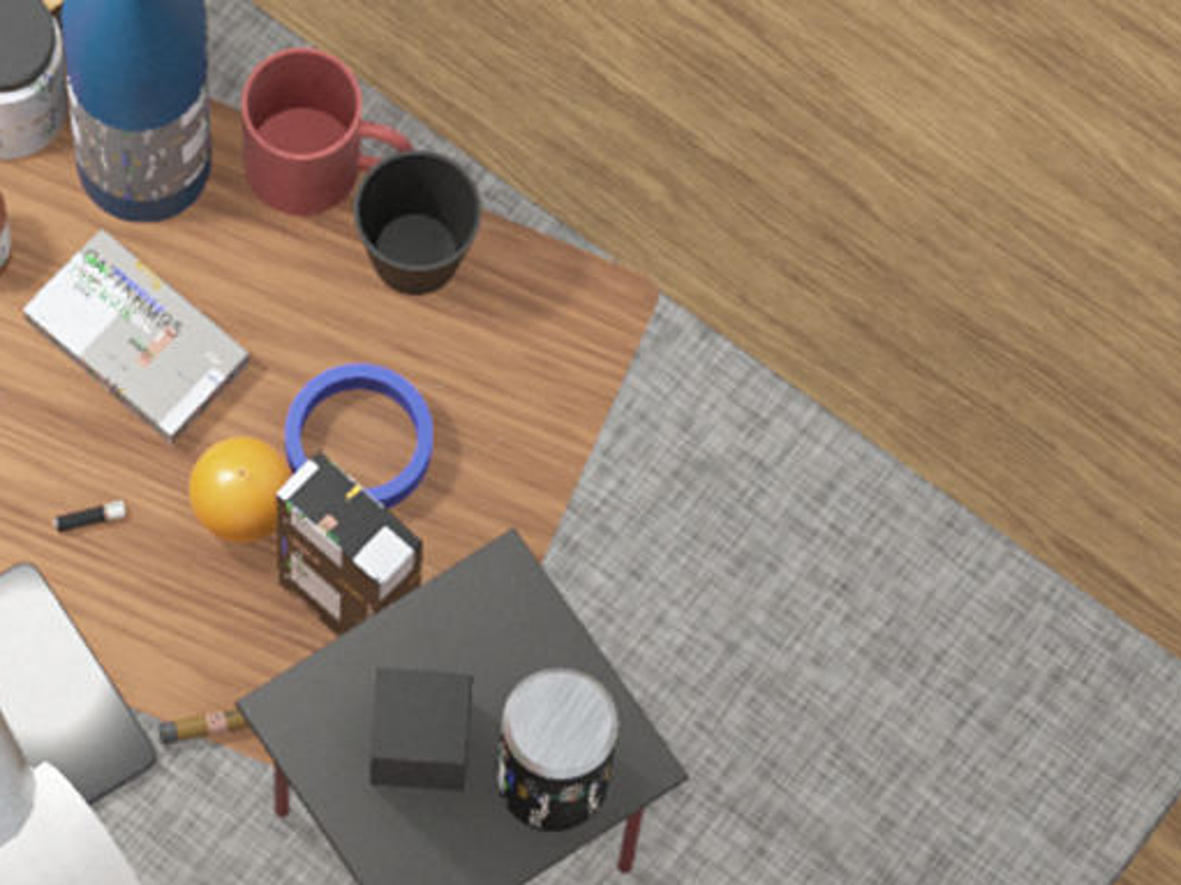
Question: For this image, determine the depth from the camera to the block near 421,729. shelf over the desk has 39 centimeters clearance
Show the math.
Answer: Physical span ~ 5.5 cm
Edge pixels: (372, 726), (467, 732)
Span in the image = sqrt((467 - 372)**2 + (732 - 726)**2) = 95 px
Focal length ~ 5910 px
Distance from the camera = focal length * physical span / span in the image = 5910 * 5.5 / 95 = 342.2 cm
